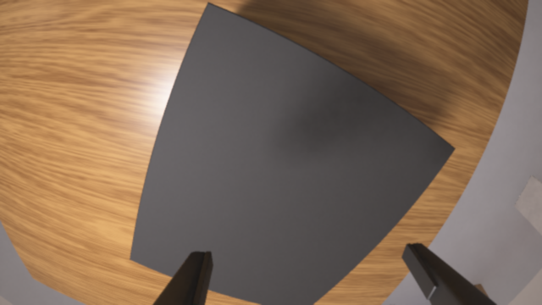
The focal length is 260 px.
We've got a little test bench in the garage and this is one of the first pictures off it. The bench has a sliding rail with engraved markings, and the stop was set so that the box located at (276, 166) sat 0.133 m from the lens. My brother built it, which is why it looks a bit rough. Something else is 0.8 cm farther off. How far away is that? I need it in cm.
14.1 cm
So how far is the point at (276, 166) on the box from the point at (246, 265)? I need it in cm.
Approximately 8.4 cm
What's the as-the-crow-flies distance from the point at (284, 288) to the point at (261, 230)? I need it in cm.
Approximately 6.9 cm
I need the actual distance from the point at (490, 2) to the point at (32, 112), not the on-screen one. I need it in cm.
Approximately 47.6 cm
